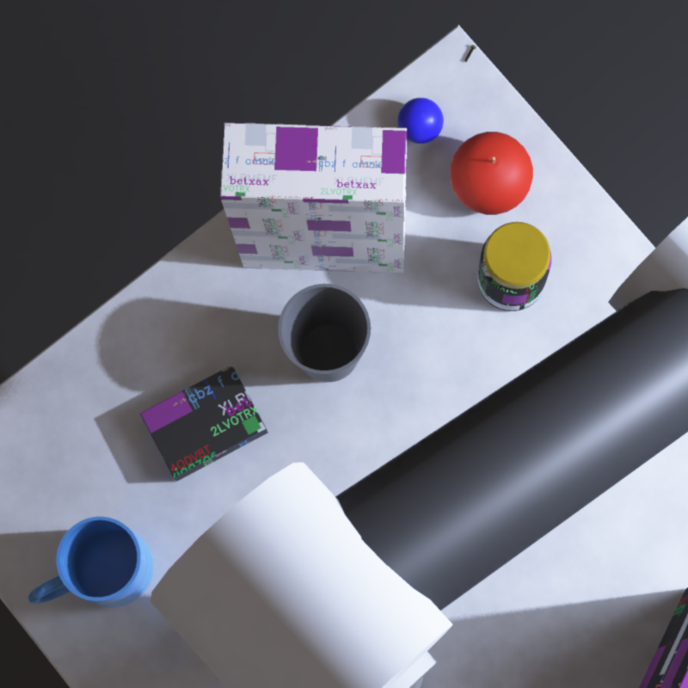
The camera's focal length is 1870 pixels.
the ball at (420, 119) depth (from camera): 1.72 m
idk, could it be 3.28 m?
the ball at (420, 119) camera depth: 1.72 m
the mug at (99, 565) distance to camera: 1.67 m
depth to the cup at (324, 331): 1.71 m
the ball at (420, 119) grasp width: 0.04 m
